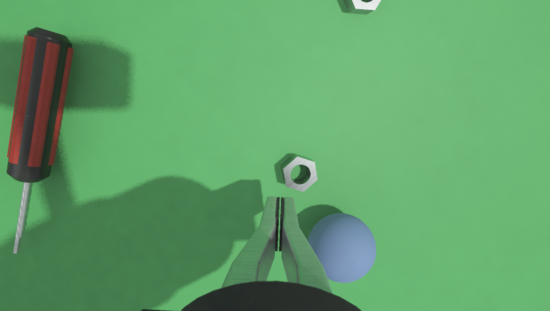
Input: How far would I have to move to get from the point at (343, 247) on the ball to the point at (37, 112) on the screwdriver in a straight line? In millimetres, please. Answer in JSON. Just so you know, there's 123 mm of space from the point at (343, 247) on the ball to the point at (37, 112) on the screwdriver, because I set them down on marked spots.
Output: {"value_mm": 123}
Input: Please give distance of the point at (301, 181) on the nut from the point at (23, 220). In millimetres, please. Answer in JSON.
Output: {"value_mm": 113}
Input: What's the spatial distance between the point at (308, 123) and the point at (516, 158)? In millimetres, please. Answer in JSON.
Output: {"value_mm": 112}
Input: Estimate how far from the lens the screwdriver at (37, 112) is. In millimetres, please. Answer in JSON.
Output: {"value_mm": 107}
